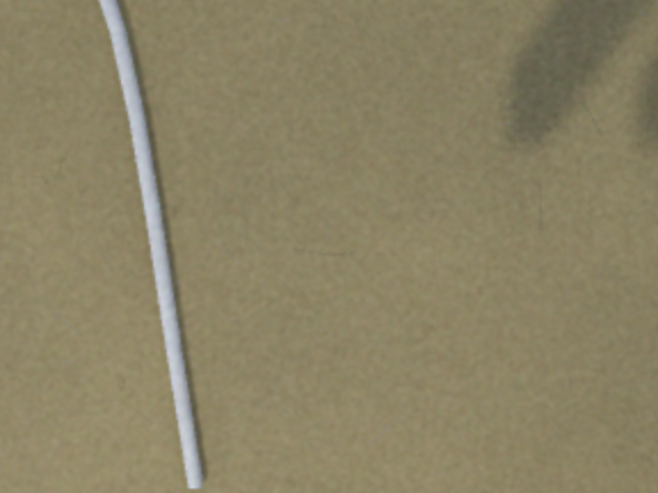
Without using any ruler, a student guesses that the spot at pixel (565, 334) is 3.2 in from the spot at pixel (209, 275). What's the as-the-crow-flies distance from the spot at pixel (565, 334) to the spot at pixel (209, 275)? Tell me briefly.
About 4.5 in.
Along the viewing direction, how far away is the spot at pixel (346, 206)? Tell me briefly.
Approximately 11.3 in.
